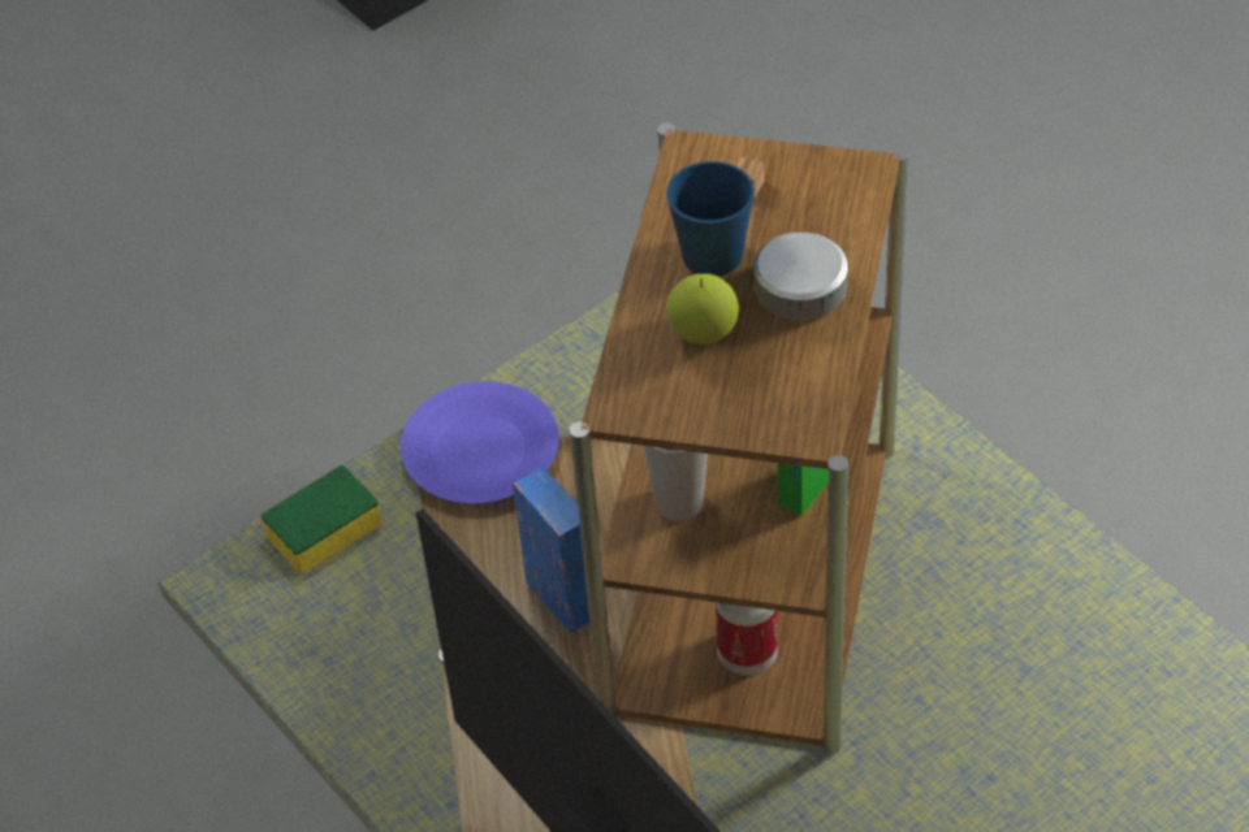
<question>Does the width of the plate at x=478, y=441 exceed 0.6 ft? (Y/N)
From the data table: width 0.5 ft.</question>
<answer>N.</answer>
